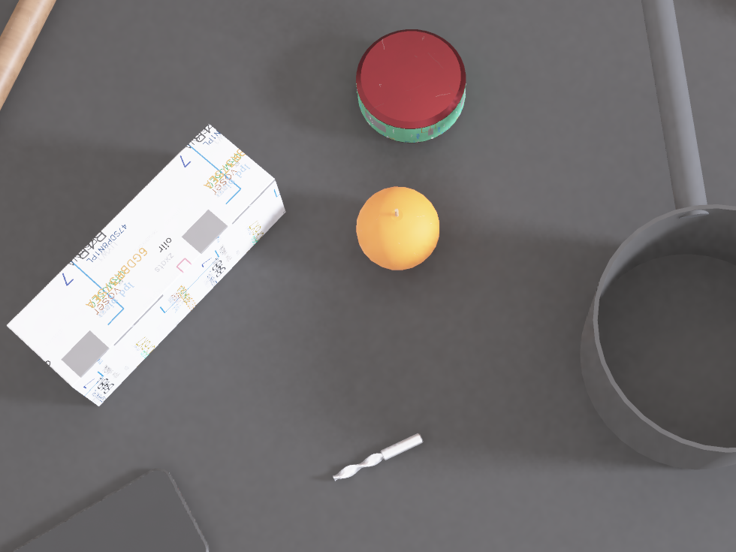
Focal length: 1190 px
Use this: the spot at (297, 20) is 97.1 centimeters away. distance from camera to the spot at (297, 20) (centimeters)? 97.1 centimeters.
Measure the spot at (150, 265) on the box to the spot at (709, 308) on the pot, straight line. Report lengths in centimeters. Around 41 centimeters.
